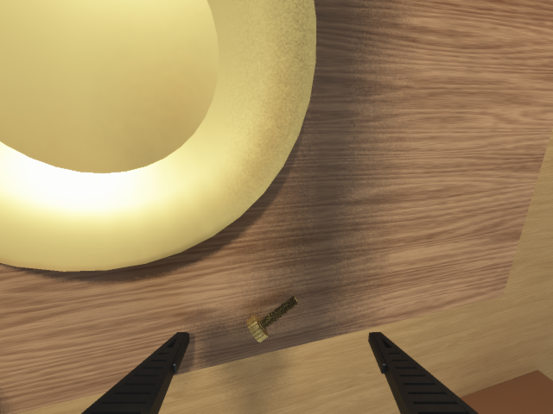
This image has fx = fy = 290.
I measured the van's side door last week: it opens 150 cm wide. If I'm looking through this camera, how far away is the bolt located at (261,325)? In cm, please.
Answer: 16 cm
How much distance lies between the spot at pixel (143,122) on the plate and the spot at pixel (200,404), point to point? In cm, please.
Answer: 113 cm
